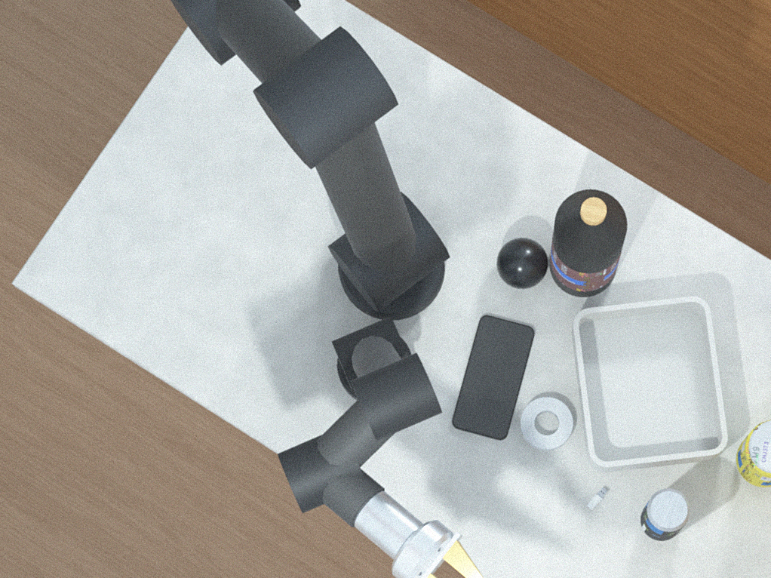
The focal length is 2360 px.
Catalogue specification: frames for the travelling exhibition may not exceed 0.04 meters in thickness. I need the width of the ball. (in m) about 0.07 metres
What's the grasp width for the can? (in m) about 0.05 metres
